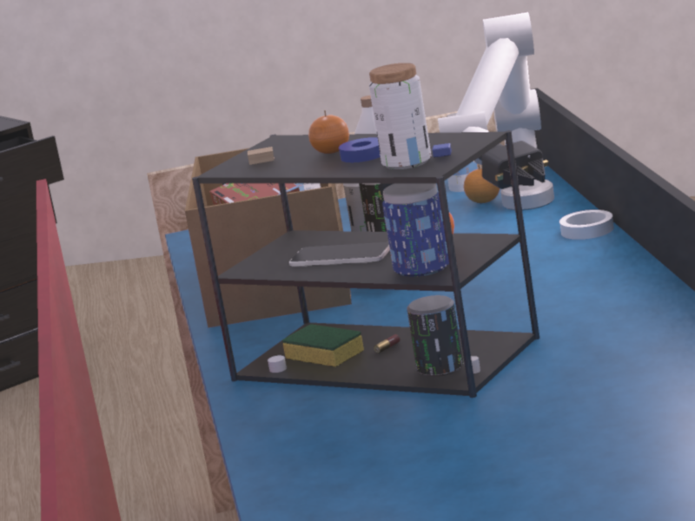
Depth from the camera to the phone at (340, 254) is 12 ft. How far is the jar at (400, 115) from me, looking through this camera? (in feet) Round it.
11 ft
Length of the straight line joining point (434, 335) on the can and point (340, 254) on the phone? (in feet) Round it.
1 ft
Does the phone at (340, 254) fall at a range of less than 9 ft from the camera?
no
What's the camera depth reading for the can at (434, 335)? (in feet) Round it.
12 ft
